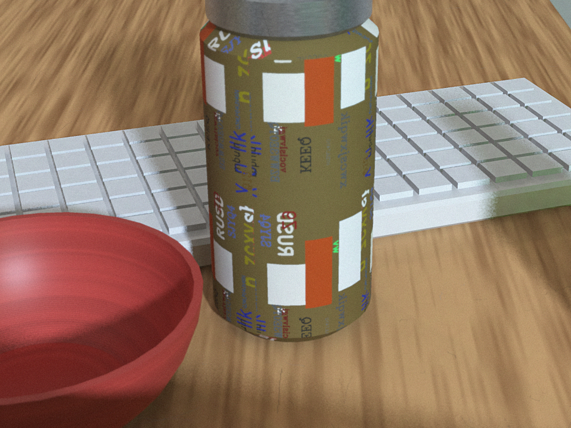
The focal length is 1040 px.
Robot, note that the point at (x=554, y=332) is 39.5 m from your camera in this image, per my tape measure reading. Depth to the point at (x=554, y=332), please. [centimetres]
That 39.5 m doesn't fit this picture. I'd estimate 39.5 centimeters.
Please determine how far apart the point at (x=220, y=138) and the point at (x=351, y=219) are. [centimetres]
5.5 centimeters.
